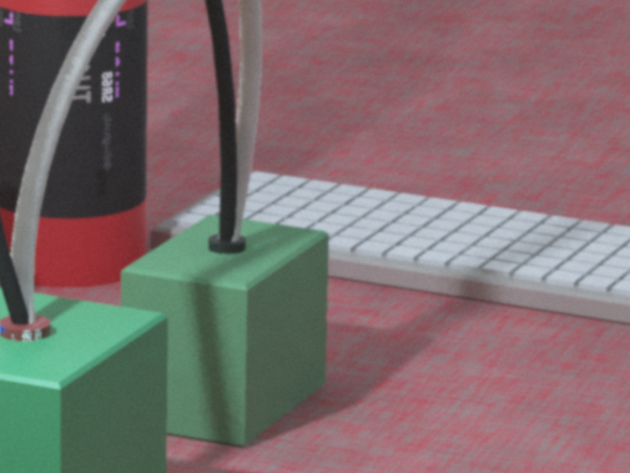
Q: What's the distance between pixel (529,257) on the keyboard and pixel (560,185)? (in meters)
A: 0.2 m.
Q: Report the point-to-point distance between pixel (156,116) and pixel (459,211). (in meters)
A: 0.31 m.
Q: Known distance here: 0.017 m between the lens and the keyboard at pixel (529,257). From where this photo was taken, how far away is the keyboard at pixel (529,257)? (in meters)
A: I think there's been a mix-up: it looks like 2.15 m, not 0.017 m.
